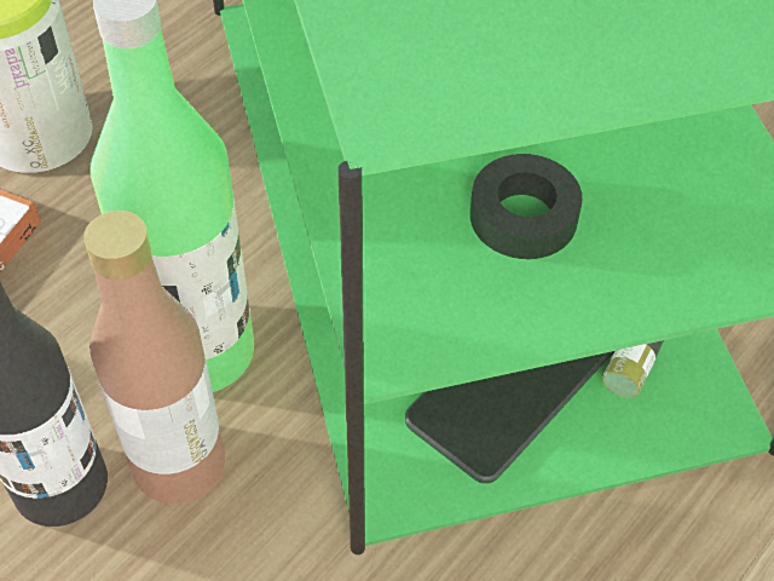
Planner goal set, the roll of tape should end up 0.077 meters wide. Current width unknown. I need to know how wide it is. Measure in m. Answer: I'd put it at 0.058 meters.
